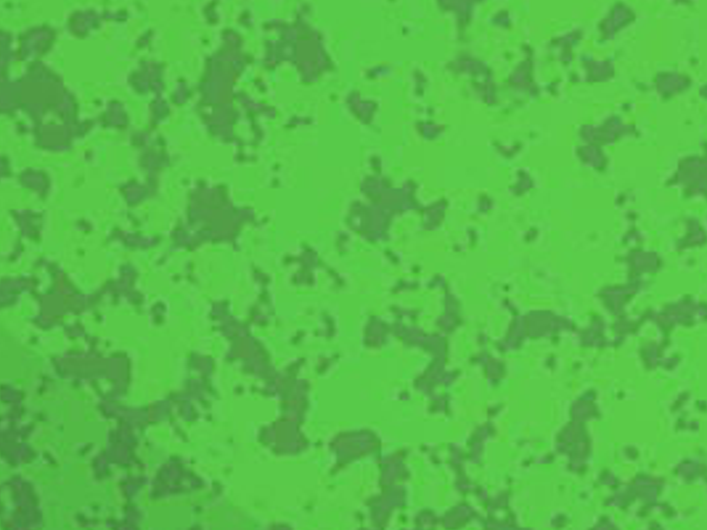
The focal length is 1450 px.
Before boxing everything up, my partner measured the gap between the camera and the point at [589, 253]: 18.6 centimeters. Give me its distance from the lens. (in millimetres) 186 millimeters
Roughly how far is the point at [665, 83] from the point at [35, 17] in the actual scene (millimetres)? 82 millimeters
